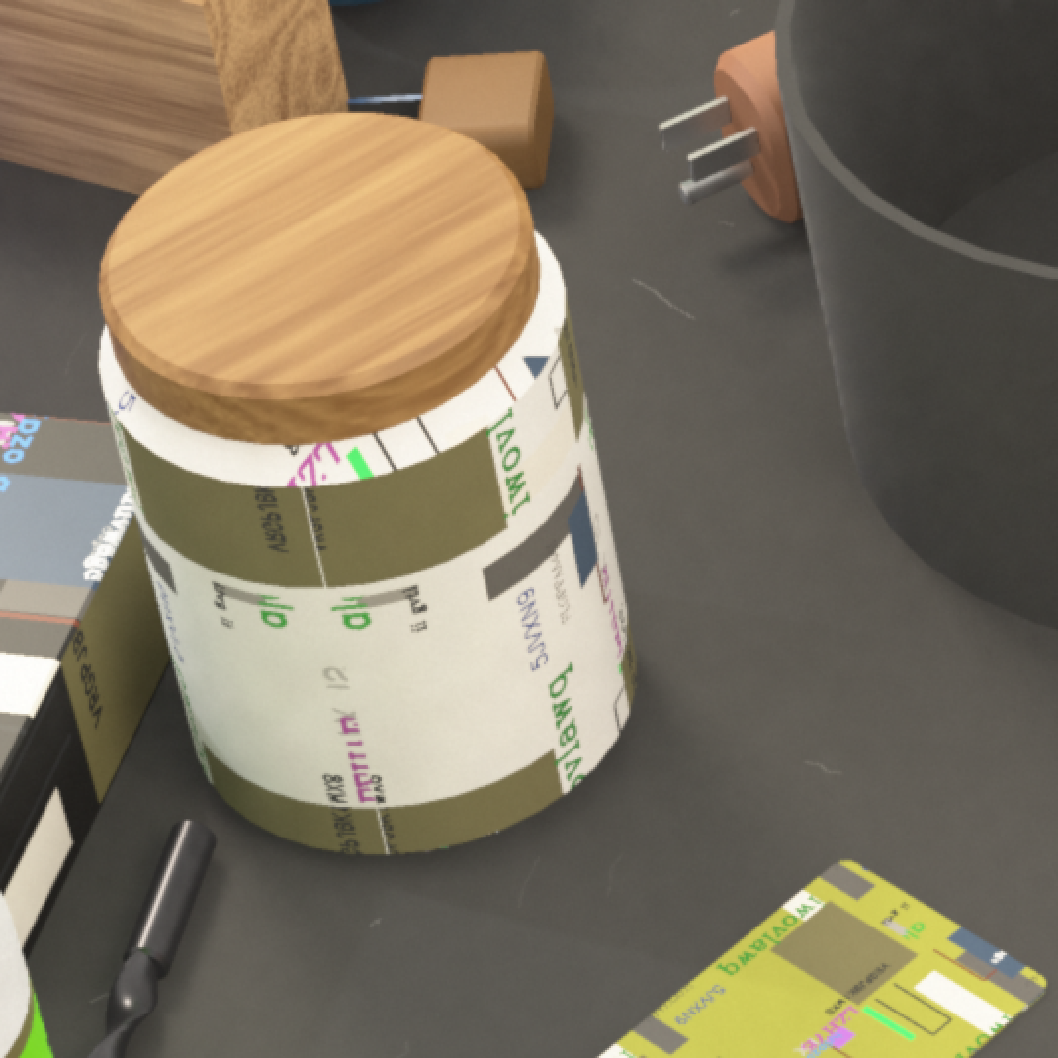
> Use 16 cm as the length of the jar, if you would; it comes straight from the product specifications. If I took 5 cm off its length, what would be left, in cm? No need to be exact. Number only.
11
